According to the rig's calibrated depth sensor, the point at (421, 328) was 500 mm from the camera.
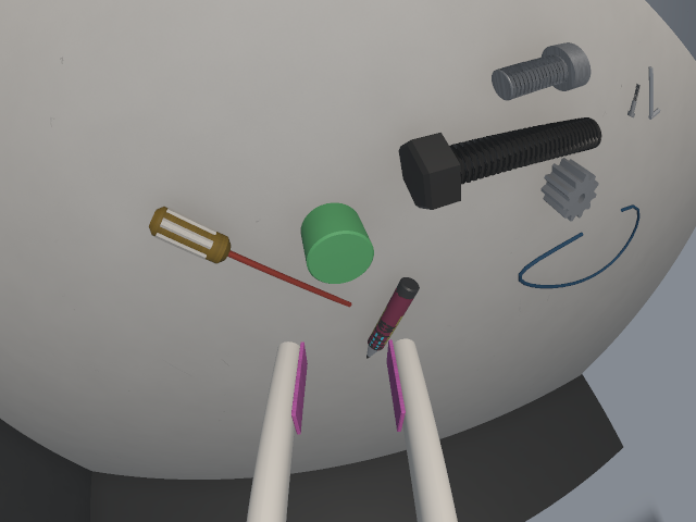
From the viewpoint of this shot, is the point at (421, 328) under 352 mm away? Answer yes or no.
no

